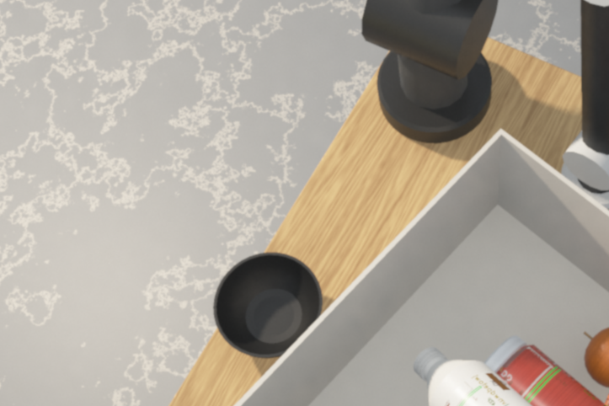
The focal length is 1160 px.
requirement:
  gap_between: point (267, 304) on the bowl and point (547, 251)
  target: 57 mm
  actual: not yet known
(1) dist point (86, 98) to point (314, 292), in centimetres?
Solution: approximately 111.8 cm
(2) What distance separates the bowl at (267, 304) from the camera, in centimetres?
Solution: approximately 121.9 cm
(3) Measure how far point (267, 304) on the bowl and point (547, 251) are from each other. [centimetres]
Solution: approximately 29.7 cm
